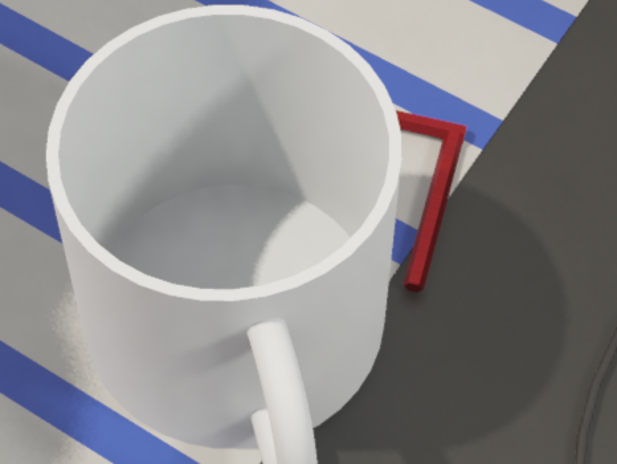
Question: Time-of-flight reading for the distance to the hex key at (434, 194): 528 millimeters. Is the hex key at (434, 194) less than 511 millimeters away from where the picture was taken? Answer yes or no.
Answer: No.

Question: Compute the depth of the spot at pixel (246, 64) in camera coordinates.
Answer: 475 millimeters.

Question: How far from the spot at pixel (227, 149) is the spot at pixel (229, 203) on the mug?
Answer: 22 millimeters.

